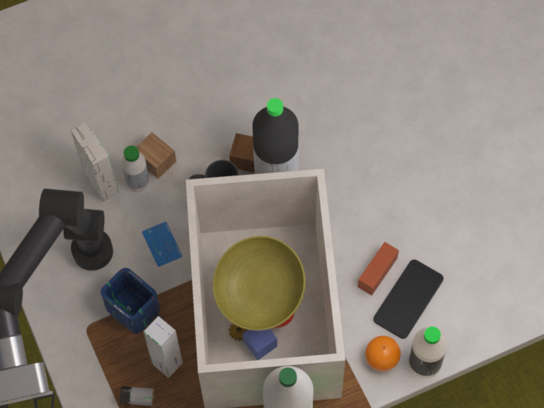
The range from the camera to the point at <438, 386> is 11.5 feet.
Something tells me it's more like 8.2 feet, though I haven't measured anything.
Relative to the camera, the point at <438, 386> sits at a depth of 11.5 feet.
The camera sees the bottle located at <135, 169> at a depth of 9 feet.
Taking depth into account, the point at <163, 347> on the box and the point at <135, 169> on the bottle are 1.3 feet apart.
